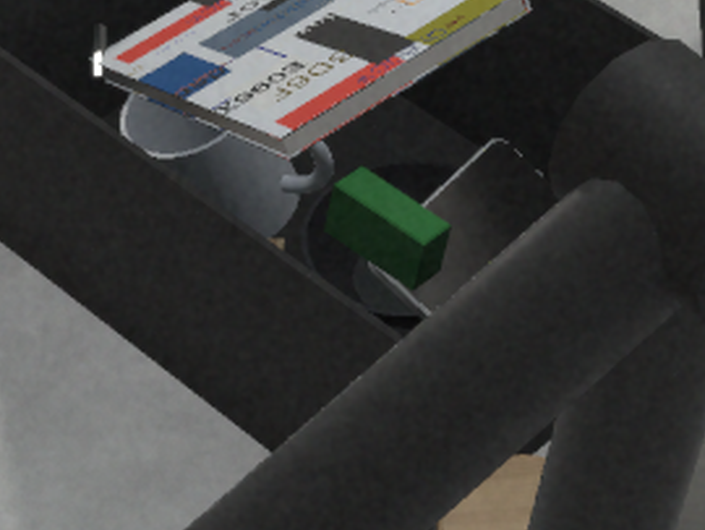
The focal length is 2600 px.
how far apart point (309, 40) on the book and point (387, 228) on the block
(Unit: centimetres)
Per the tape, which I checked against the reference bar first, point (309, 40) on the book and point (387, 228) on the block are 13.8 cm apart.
13.8

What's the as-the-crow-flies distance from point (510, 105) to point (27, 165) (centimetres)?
35.7

